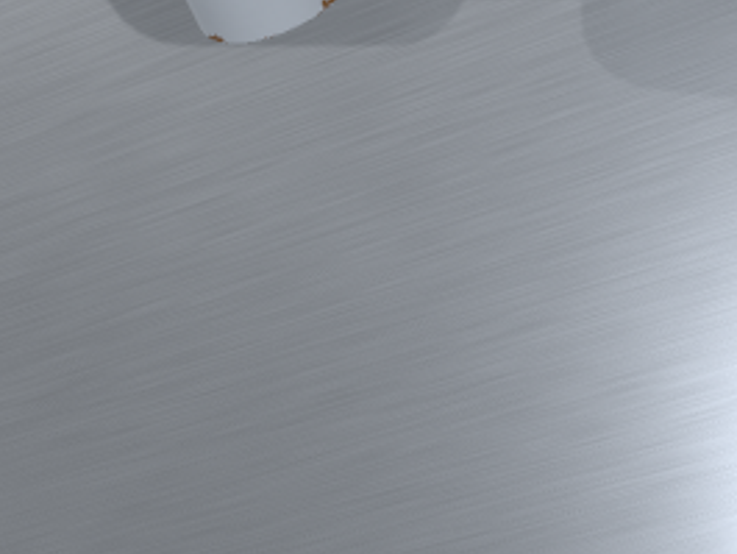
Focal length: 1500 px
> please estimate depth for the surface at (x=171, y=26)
17.4 centimeters
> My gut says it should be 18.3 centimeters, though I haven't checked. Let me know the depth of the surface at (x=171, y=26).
17.4 centimeters
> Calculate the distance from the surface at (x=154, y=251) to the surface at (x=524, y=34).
5.7 centimeters
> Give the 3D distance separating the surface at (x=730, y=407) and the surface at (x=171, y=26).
9.6 centimeters
